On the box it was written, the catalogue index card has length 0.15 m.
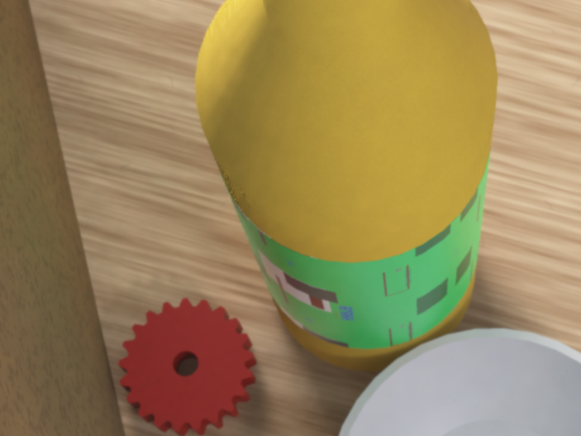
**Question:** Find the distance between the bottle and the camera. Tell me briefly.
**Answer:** About 0.329 m from the camera.

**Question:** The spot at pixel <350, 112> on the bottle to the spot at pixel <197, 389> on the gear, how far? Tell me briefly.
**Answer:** Somewhere around 0.219 m.

